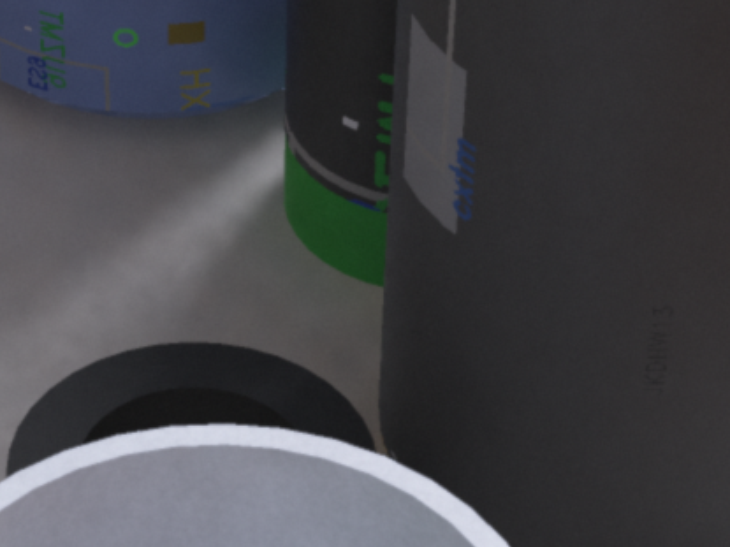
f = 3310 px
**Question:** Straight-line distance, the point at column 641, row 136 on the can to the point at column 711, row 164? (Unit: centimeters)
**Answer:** Roughly 1 centimetre.

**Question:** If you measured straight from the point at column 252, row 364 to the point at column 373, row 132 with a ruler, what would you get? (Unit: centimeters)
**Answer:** It's about 4.5 centimetres.

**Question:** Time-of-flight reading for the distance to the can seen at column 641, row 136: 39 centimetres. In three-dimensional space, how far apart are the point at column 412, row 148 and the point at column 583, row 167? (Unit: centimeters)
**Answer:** Straight line: 3 centimetres.

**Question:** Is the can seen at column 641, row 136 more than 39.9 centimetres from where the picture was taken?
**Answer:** No

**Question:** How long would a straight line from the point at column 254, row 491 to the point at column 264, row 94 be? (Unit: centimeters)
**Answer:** Straight line: 18.7 centimetres.

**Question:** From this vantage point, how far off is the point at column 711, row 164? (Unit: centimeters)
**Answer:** 39.3 centimetres.

